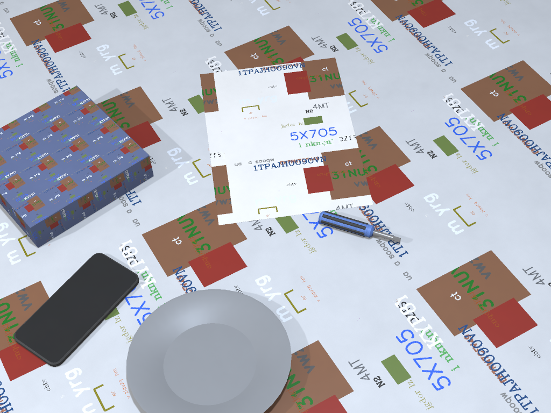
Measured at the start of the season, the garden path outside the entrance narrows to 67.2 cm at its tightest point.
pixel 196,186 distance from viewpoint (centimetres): 133.3
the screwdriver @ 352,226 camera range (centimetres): 125.8
